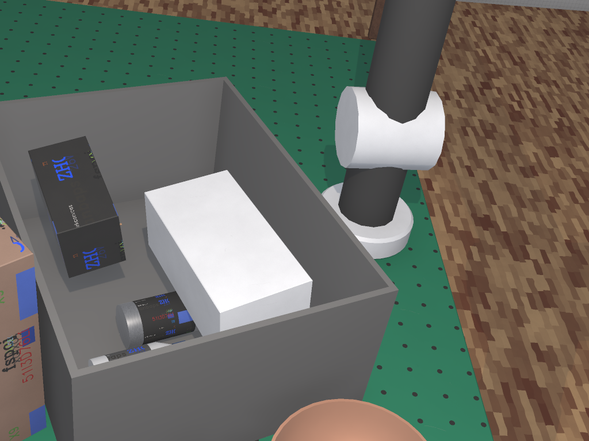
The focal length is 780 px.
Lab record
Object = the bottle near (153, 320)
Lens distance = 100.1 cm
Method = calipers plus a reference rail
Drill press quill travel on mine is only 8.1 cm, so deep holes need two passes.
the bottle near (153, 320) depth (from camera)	100.1 cm
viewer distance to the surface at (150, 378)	77.6 cm
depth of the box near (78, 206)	97.1 cm
